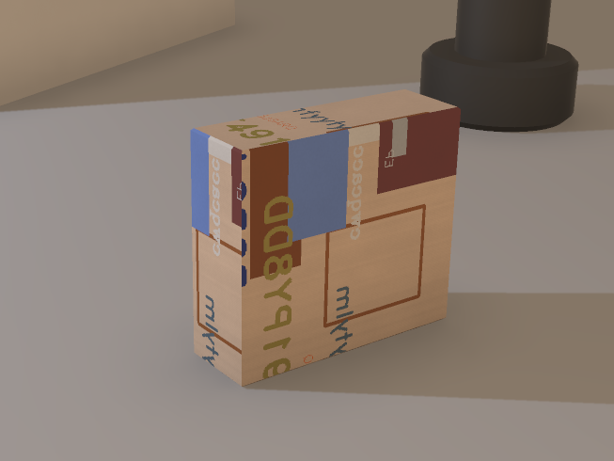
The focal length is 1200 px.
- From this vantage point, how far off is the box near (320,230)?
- Its depth is about 38.4 centimeters.
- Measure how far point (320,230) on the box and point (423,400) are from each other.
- Just about 6.3 centimeters.
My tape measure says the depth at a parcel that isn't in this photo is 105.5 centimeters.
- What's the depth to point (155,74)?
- It's 75.2 centimeters away.
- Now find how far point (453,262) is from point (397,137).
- About 10.6 centimeters.
